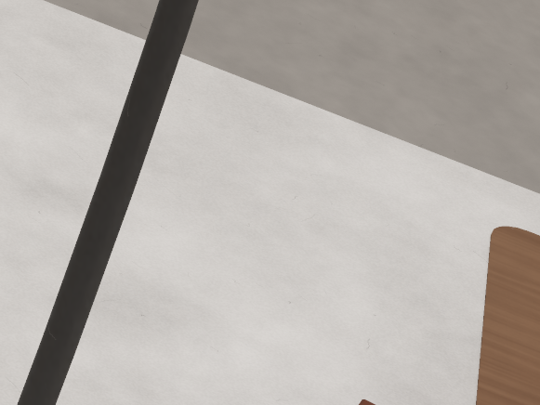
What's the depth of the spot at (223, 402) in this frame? ~1291 mm.
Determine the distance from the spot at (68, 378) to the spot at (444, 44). ~2838 mm.
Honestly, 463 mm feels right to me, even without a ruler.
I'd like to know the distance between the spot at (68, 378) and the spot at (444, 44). ~2838 mm.
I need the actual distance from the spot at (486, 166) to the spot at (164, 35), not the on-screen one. ~3045 mm.
